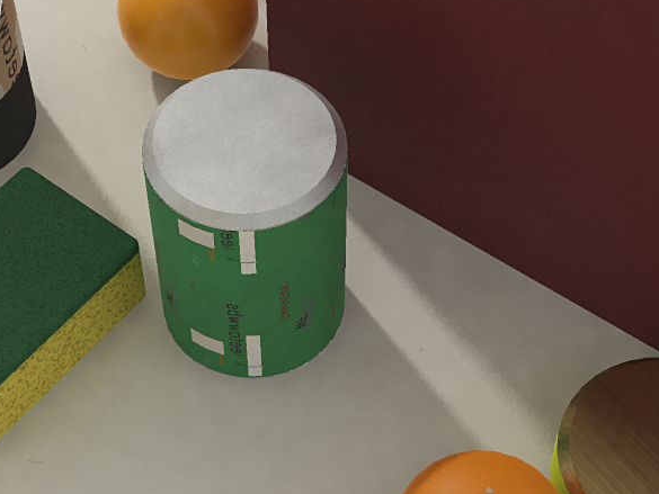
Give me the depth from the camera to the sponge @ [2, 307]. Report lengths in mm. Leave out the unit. 673
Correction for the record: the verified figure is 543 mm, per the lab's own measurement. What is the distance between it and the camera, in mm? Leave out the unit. 543
